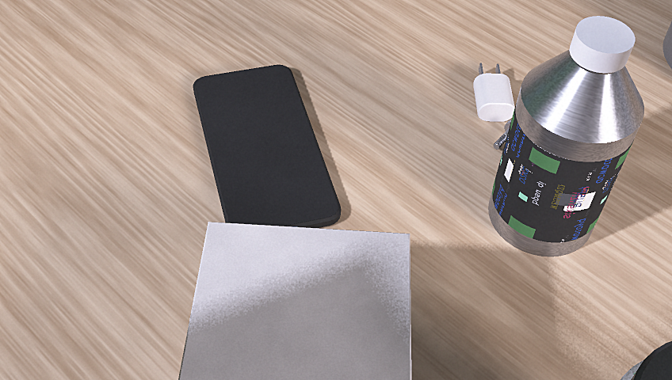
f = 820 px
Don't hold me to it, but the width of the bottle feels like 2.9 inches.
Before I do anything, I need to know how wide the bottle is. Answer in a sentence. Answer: The physical width of the bottle comes out to 2.6 inches.
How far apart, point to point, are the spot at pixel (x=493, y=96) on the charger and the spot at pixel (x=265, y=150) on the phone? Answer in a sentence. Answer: The distance from the spot at pixel (x=493, y=96) on the charger to the spot at pixel (x=265, y=150) on the phone is 6.5 inches.
